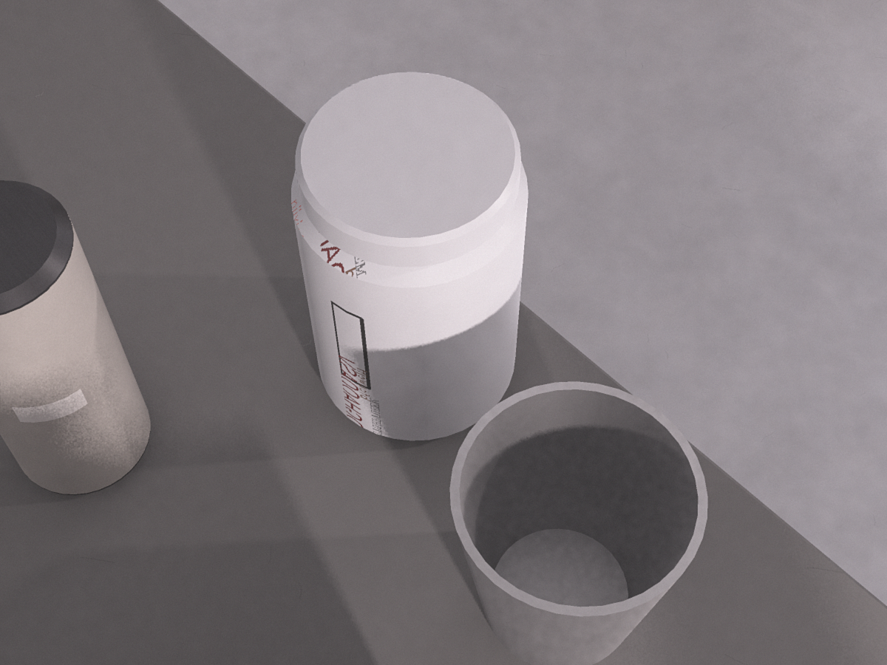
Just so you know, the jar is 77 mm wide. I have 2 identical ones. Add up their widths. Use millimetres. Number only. 154
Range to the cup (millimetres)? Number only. 485
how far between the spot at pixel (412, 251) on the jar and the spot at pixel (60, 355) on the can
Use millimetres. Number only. 121
